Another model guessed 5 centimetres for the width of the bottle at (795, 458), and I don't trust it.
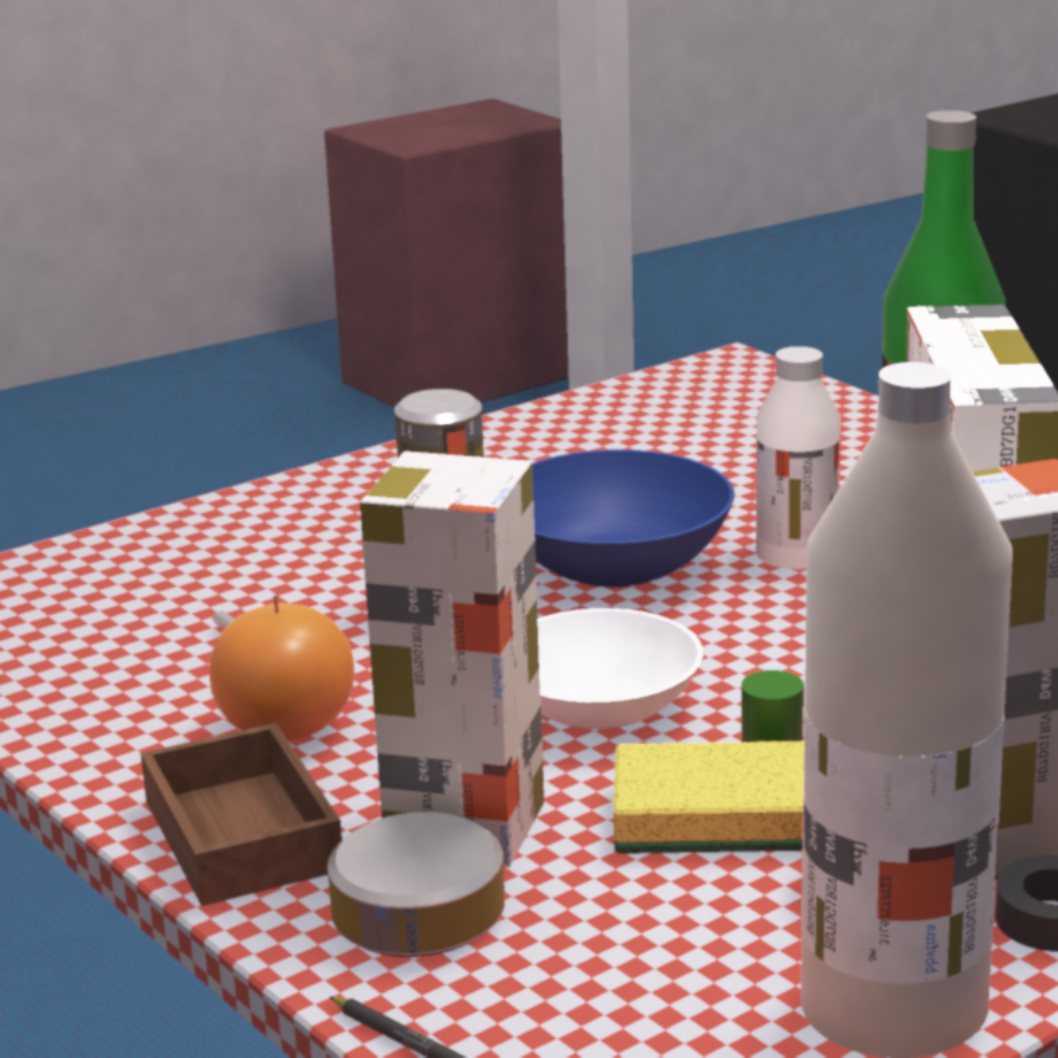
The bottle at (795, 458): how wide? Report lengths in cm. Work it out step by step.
Depth ≈ 152.0 cm
Edges: (756, 457), (838, 457)
Size in pixels = 838 - 756 = 82 px
Focal length ≈ 2350 px
Real size = depth · size in pixels / focal length = 152.0 · 82 / 2350 = 5.3 cm
